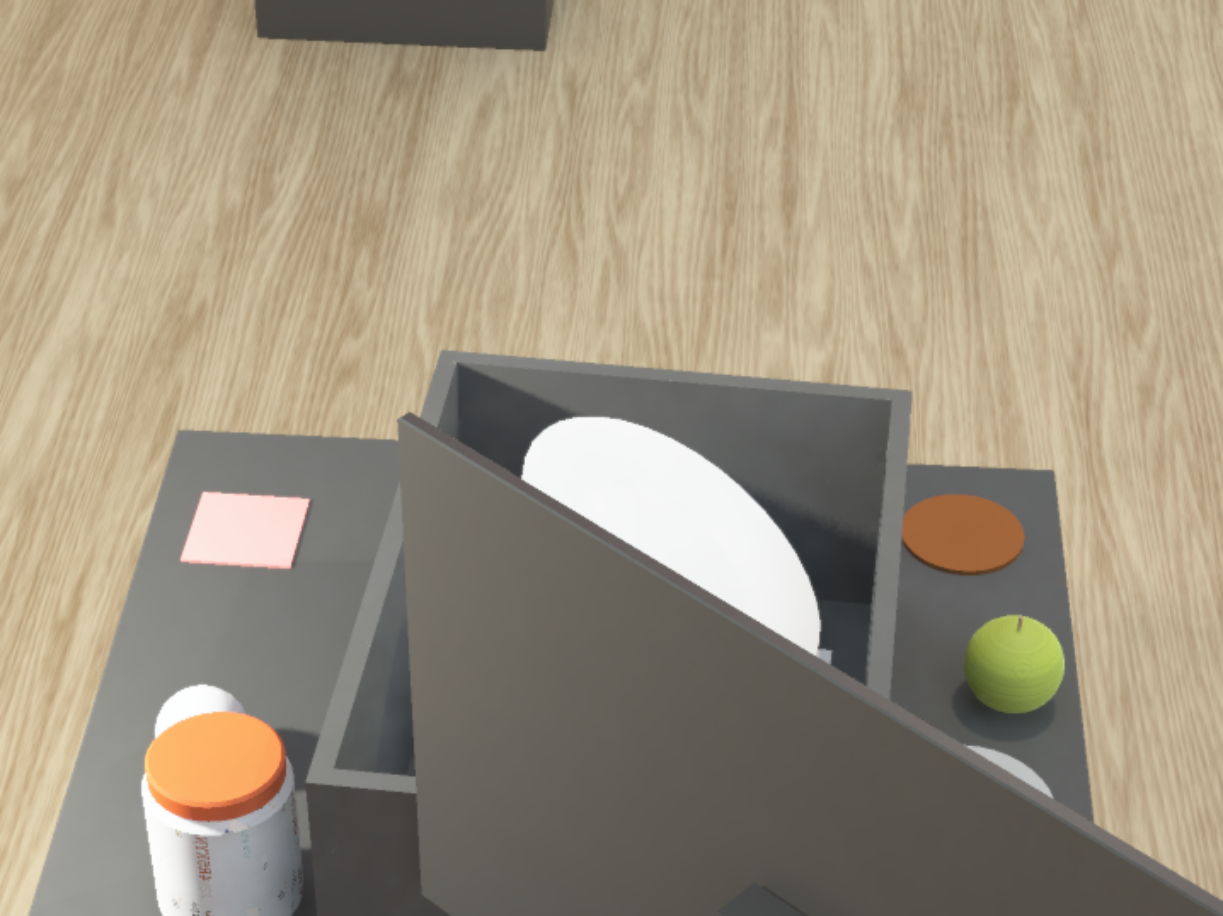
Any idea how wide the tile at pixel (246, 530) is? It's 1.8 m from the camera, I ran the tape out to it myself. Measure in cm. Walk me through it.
Distance = 180.0 cm, as given
Endpoints: (191, 526), (299, 534)
Size in pixels = sqrt((299 - 191)^2 + (534 - 526)^2) = 108 px
Focal length ≈ 2640 px
Physical size = distance * size in pixels / focal length = 180.0 * 108 / 2640 = 7.4 cm
